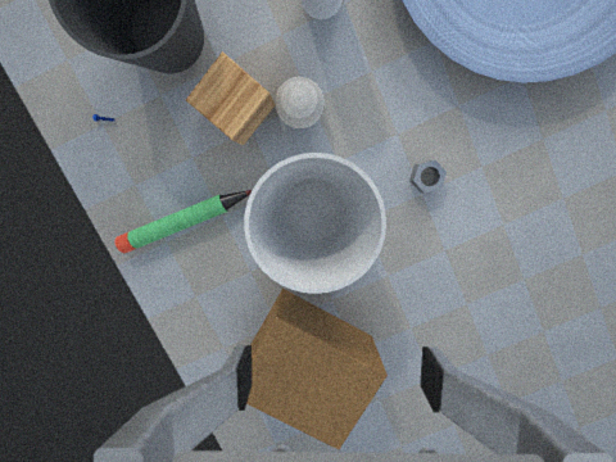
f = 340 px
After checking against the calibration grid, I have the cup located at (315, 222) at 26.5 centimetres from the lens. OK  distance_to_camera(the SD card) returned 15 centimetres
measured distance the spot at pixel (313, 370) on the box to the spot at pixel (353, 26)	24.2 centimetres
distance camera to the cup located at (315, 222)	26.5 centimetres
